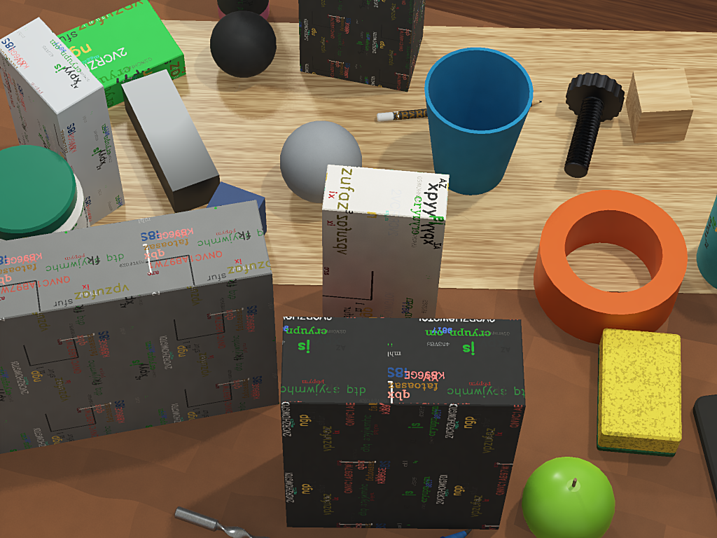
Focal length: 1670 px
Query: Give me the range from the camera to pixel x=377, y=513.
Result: 1200 mm.
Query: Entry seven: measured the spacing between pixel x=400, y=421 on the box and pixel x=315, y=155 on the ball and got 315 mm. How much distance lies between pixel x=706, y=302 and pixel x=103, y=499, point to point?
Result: 496 mm.
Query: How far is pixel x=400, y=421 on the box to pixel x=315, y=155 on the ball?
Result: 315 mm.
